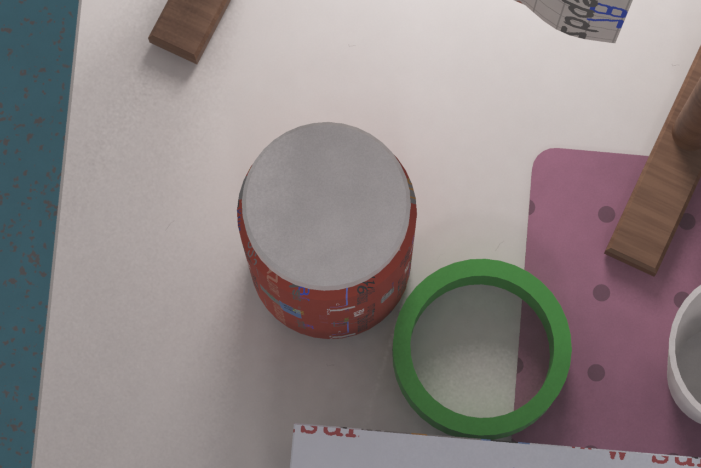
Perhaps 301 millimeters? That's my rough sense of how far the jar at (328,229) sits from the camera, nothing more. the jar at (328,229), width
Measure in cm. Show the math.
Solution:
Distance from the camera ≈ 92.5 cm
Endpoints: (238, 220), (413, 240)
Size in the image = √((413 − 238)² + (240 − 220)²) = 176 px
Focal length ≈ 1900 px
Physical size = distance from the camera × size in the image ÷ focal length = 92.5 × 176 ÷ 1900 = 8.6 cm
